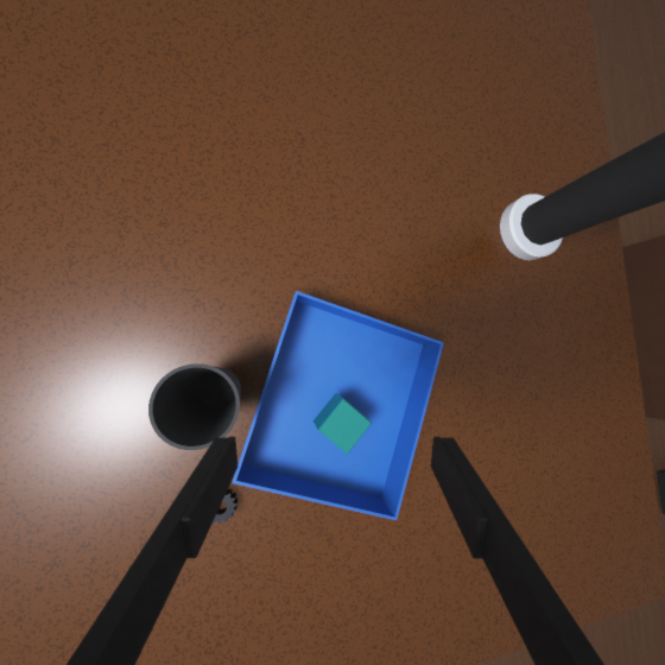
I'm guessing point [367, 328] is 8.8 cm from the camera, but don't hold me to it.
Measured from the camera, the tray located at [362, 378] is 36.5 cm away.
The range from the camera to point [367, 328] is 37 cm.
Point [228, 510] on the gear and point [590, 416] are 51 cm apart.
